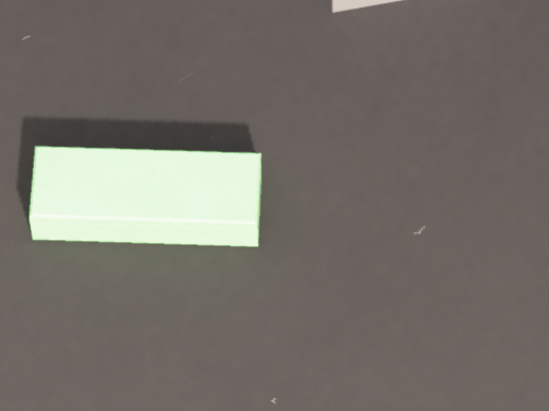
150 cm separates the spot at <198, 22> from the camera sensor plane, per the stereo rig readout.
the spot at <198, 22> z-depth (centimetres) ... 150
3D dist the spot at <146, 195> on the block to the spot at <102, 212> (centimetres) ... 2
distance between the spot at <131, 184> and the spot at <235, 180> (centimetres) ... 5
